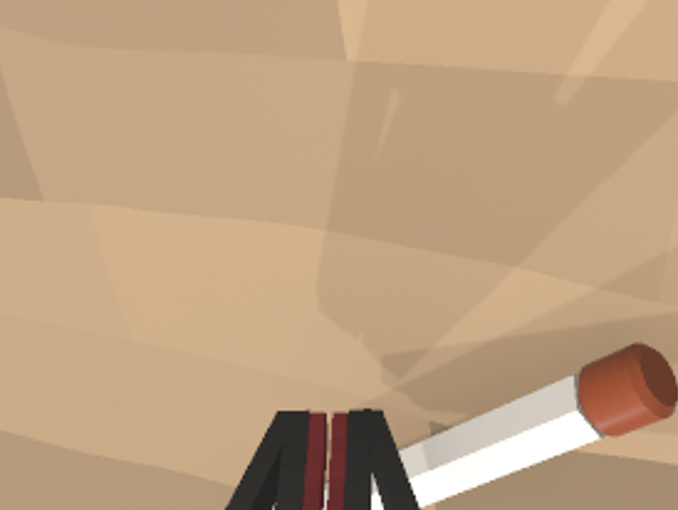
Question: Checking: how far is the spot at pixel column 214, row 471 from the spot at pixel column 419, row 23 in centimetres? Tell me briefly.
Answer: Approximately 8.6 centimeters.

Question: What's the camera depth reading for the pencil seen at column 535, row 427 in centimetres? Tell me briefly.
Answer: It's roughly 11.7 centimeters from the lens.

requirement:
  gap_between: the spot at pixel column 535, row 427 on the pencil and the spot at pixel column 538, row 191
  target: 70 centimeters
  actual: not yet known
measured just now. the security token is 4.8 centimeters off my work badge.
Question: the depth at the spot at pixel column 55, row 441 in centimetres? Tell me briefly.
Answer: Roughly 17.7 centimeters.

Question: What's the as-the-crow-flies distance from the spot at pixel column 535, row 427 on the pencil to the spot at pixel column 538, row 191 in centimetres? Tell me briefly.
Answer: Approximately 2.8 centimeters.

